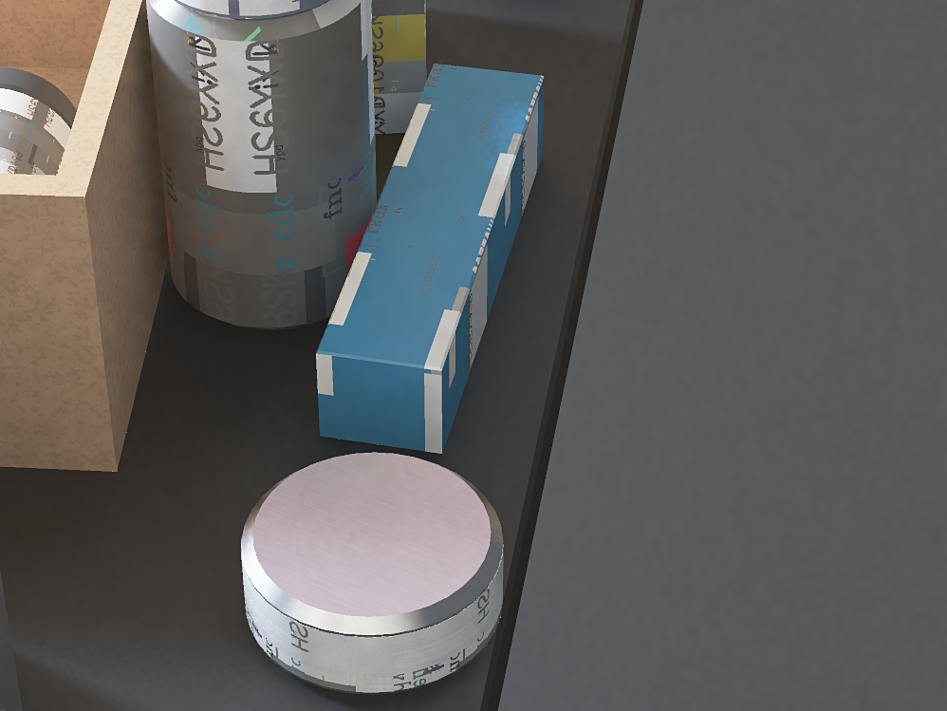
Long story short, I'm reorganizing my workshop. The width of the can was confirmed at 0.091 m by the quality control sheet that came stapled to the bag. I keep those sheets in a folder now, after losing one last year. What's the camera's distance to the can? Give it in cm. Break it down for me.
Actual size = 9.1 cm (from the question)
Edges: (243, 573), (502, 573)
Size in the image = 502 - 243 = 259 px
Focal length ≈ 2630 px
Distance = focal length × actual size / size in the image = 2630 × 9.1 / 259 = 92.4 cm
